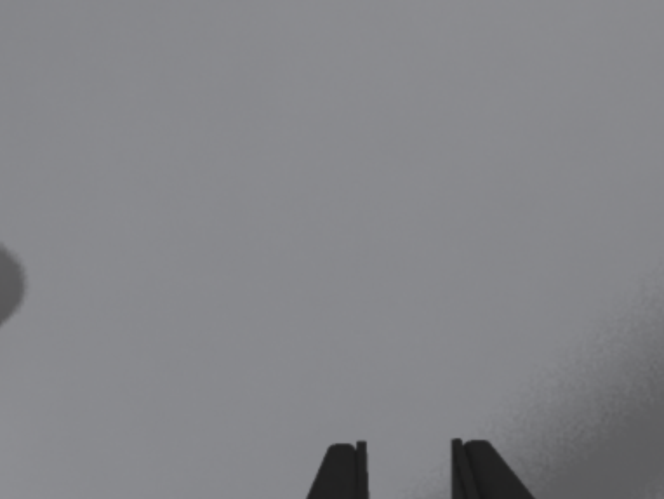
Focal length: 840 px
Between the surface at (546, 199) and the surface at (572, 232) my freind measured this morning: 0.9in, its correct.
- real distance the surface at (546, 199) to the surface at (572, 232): 0.9in.
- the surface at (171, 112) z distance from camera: 16.2in.
